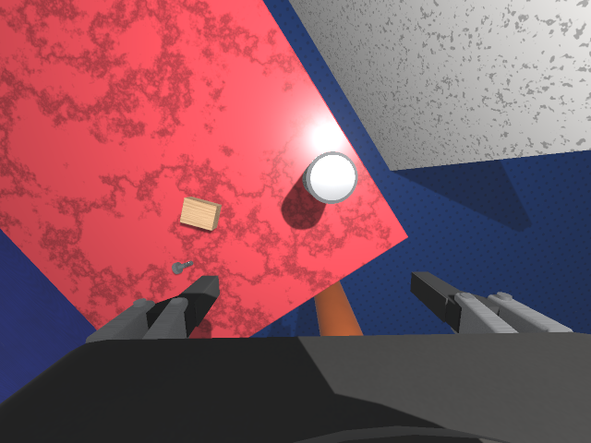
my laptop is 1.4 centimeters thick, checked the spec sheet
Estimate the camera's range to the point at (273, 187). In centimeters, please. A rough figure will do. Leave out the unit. 36
